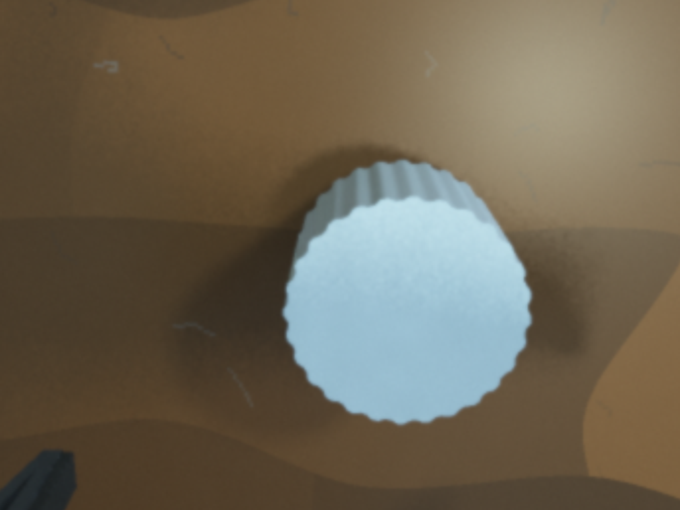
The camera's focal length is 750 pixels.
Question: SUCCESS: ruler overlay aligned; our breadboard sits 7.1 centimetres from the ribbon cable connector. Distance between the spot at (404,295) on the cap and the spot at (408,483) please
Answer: 6 centimetres

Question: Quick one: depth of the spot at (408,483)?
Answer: 15.9 centimetres

